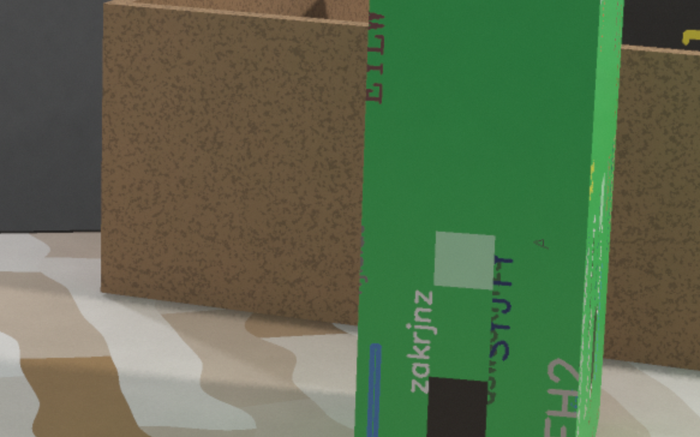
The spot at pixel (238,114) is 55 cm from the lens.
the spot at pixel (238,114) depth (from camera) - 55 cm
